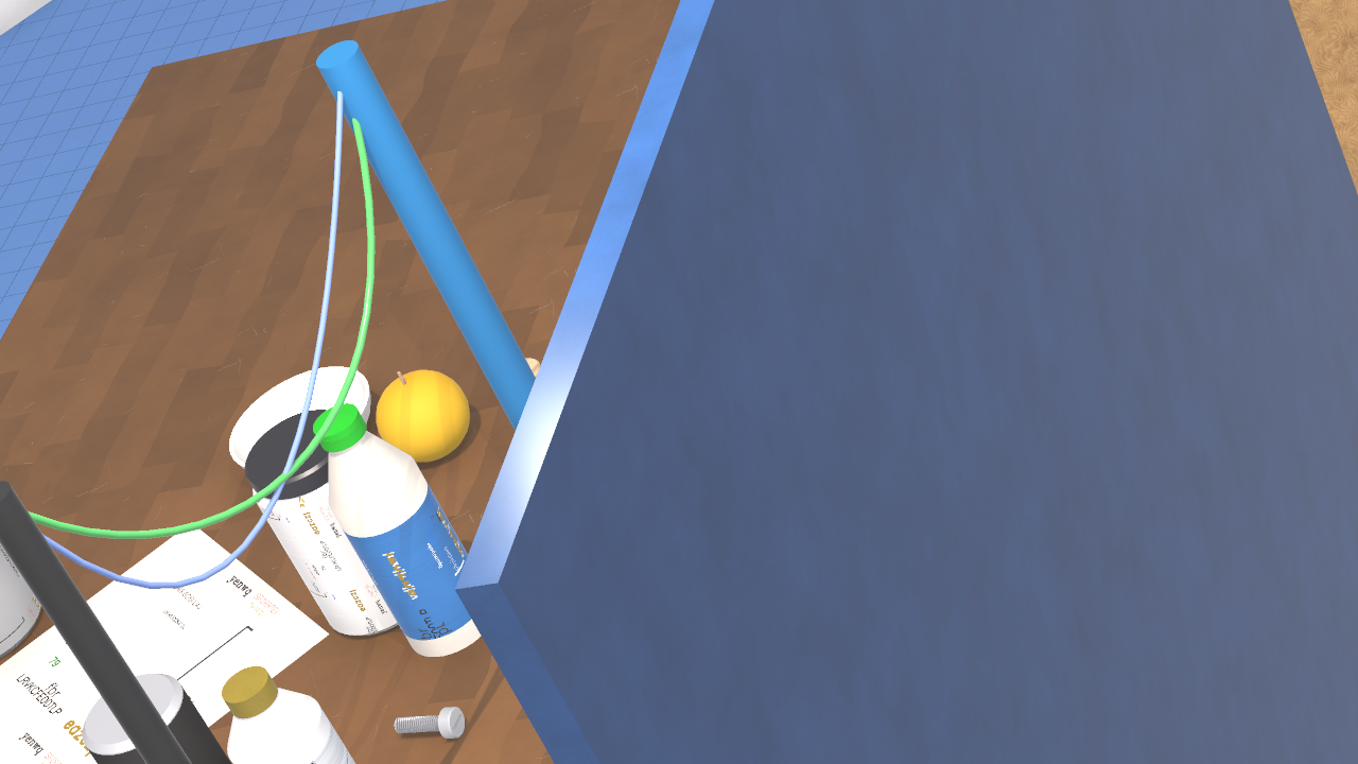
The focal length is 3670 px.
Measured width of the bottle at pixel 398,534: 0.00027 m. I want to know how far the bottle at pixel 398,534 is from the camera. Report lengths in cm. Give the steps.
0.00027 m can't be right, so I'll go by the picture.
True size ~ 5.9 cm
Edges: (356, 553), (440, 505)
Apparent size = sqrt((440 - 356)**2 + (553 - 505)**2) = 97 px
Distance = focal length * true size / apparent size = 3670 * 5.9 / 97 = 223.2 cm
